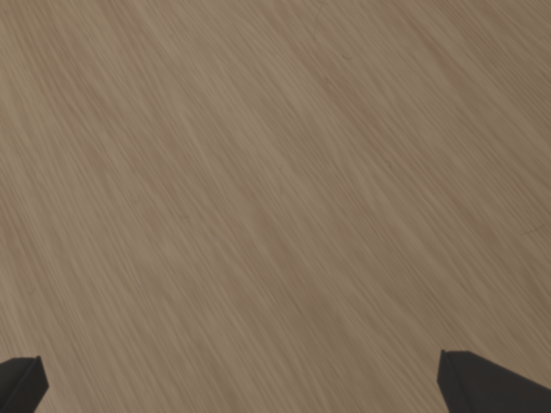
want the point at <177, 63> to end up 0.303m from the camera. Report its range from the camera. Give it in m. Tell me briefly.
It's 0.282m away.
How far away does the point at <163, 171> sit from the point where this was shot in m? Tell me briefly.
It's 0.263m away.
